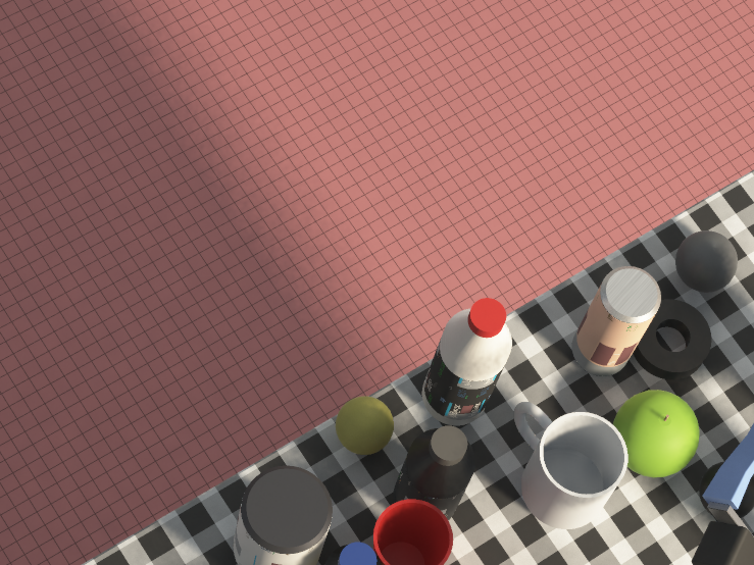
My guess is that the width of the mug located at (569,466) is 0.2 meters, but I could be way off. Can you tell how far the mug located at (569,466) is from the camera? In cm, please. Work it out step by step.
Physical size ≈ 8.6 cm
Edges: (526, 465), (626, 465)
Apparent size = 626 - 526 = 100 px
Focal length ≈ 2260 px
Depth = focal length × physical size / apparent size = 2260 × 8.6 / 100 = 194.4 cm
